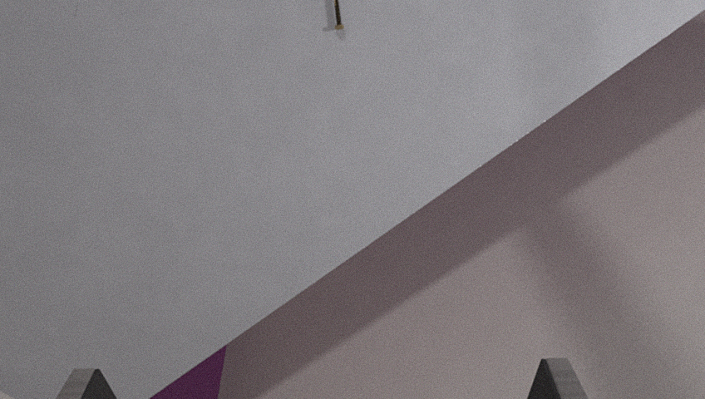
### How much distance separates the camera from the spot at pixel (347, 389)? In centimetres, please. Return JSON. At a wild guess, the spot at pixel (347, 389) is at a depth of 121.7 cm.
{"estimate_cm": 60.8}

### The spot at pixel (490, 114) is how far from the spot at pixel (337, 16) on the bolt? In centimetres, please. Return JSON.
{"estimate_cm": 15.5}

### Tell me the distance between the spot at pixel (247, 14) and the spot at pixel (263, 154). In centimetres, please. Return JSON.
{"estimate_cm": 11.2}

